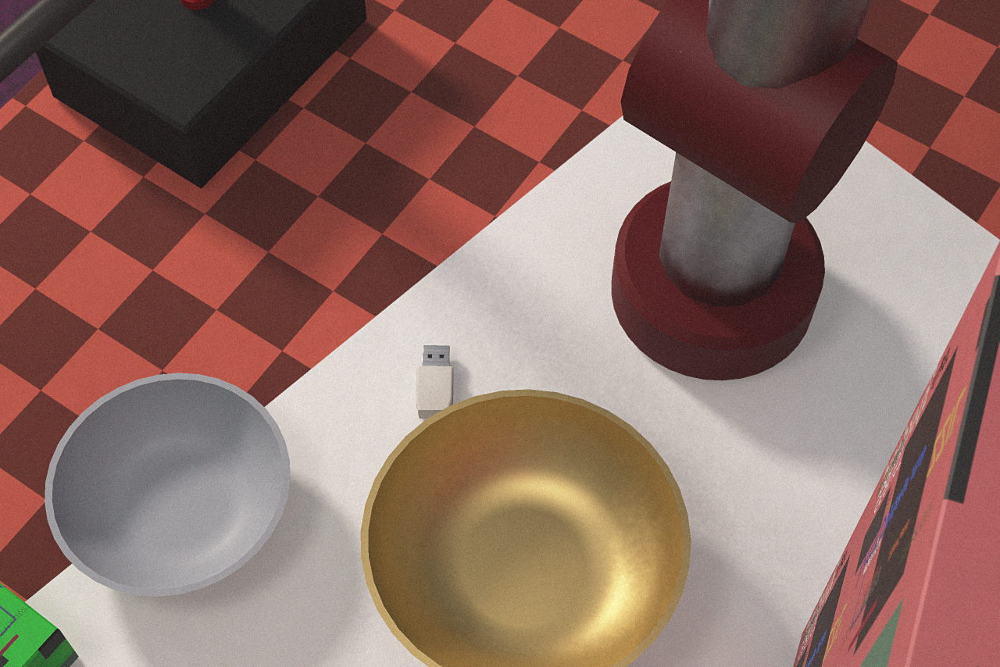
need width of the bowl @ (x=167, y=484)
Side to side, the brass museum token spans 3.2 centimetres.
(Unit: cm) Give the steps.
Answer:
Depth ≈ 64.5 cm
Edges: (52, 531), (284, 438)
Apparent size = √((284 − 52)² + (531 − 438)²) = 250 px
Focal length ≈ 1580 px
True size = depth × apparent size / focal length = 64.5 × 250 / 1580 = 10.2 cm
